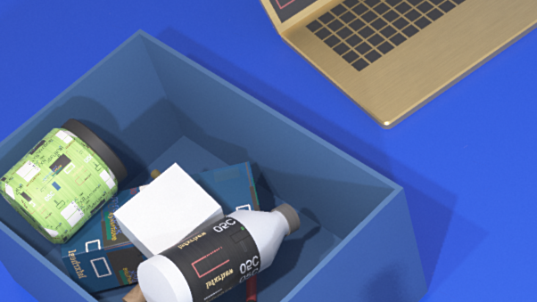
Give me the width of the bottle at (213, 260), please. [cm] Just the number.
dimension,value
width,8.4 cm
8.4
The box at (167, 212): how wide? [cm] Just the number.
11.5
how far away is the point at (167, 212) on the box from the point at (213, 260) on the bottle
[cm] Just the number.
10.9
